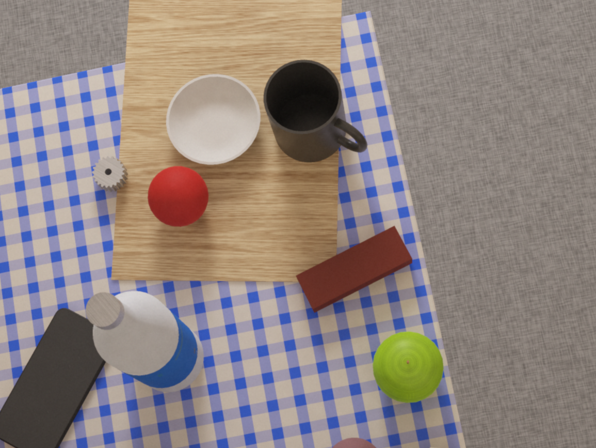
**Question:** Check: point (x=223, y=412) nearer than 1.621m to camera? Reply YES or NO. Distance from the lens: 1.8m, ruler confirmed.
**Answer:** NO

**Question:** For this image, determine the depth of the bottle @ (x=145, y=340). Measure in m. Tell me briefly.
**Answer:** That's 1.534m.

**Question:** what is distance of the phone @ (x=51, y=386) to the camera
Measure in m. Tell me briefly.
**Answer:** The depth is 1.82m.

